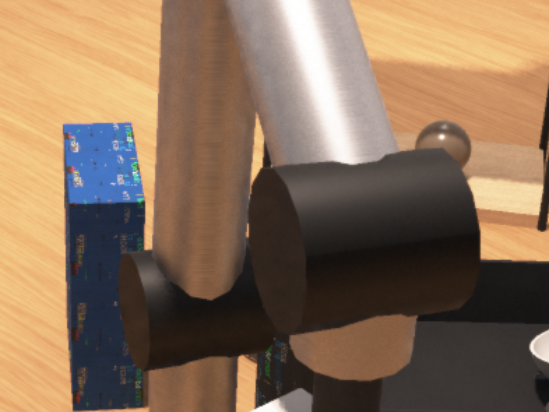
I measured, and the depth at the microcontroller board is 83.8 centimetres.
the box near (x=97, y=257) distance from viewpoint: 128.4 centimetres
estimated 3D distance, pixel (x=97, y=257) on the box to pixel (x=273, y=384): 18.7 centimetres
